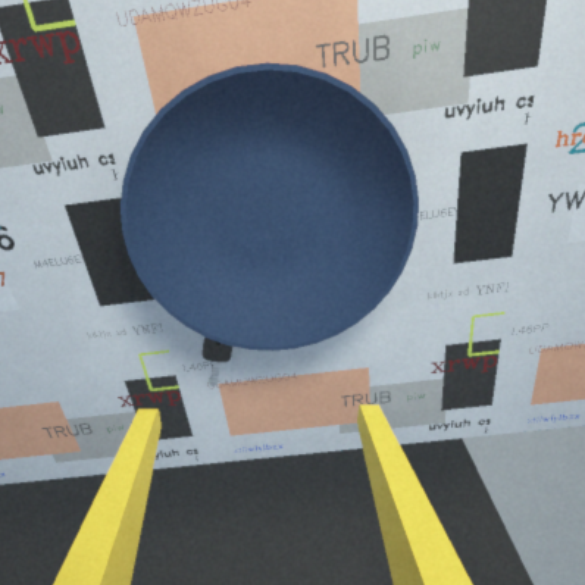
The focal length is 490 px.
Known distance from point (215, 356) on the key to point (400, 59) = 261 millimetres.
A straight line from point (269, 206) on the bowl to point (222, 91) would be 88 millimetres long.
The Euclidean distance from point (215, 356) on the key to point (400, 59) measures 261 millimetres.
